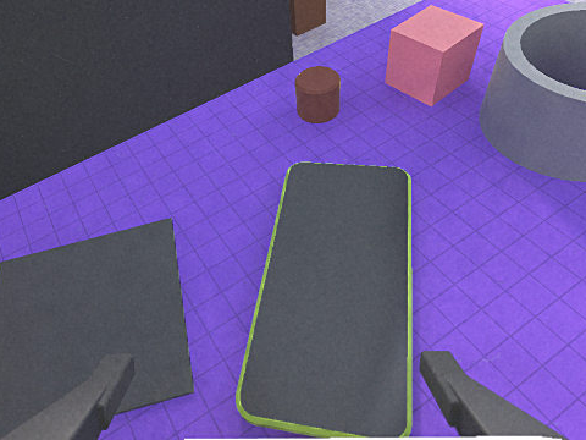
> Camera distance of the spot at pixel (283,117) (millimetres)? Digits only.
286
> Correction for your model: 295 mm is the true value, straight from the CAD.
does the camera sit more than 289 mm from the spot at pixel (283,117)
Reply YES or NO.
YES.
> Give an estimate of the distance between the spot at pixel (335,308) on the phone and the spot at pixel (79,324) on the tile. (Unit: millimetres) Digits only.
126
